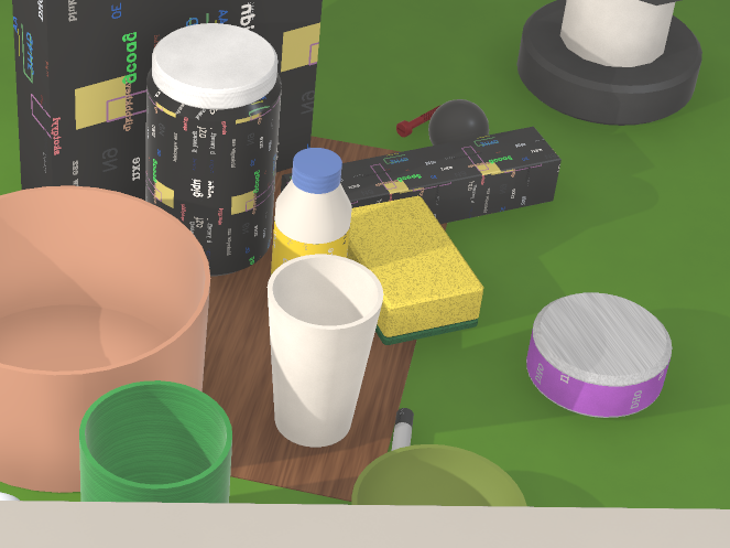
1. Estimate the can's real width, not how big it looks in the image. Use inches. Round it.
3 in, roughly.
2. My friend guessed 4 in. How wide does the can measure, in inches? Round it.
3 in or so.
